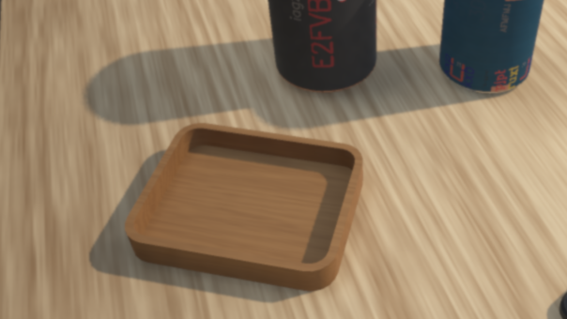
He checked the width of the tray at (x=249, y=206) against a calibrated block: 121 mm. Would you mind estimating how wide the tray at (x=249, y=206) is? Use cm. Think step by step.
Physical size ~ 12.1 cm, as given
No estimate is needed, so the answer is 12.1 cm.
